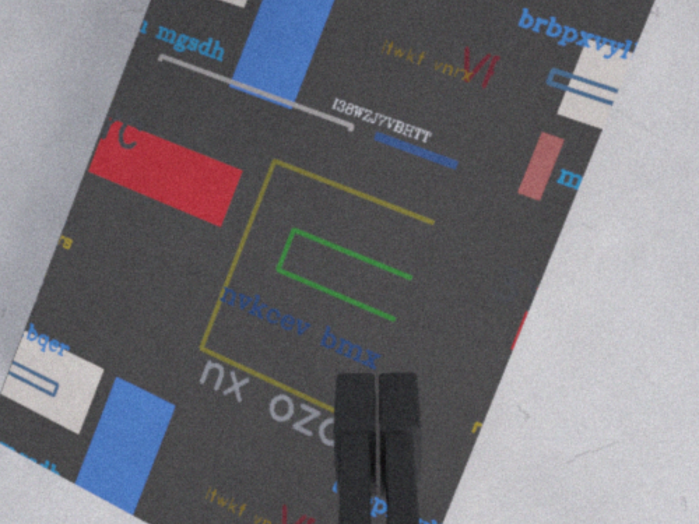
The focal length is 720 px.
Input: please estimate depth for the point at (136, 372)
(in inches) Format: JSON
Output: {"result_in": 8}
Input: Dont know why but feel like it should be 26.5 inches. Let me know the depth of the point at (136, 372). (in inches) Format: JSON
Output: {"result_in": 8}
